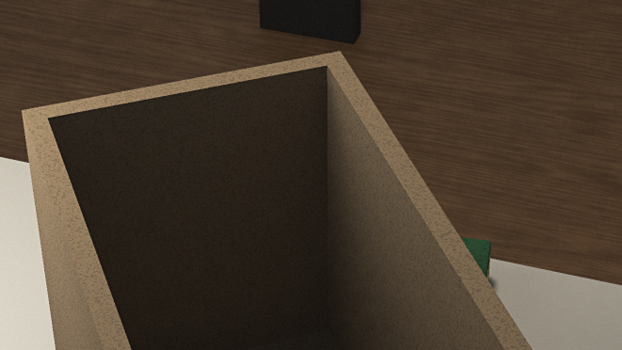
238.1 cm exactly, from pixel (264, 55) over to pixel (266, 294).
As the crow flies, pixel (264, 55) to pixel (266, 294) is 238.1 cm.
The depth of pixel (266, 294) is 139.3 cm.
